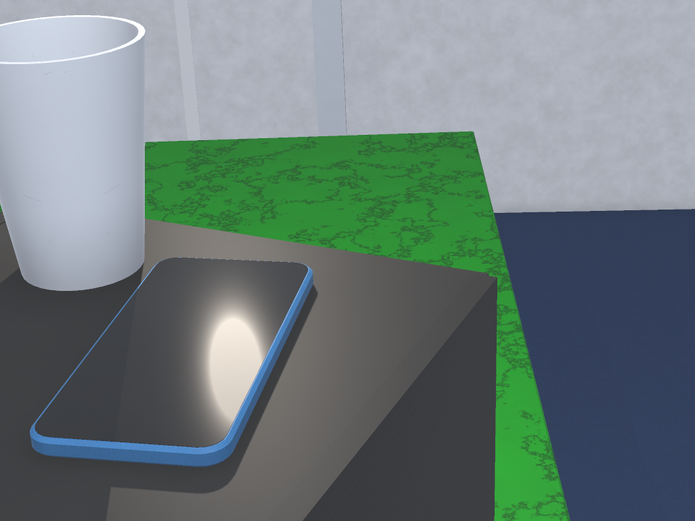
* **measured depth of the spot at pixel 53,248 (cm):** 56.4
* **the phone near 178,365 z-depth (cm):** 49.1
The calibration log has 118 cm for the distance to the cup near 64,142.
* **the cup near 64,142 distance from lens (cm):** 118
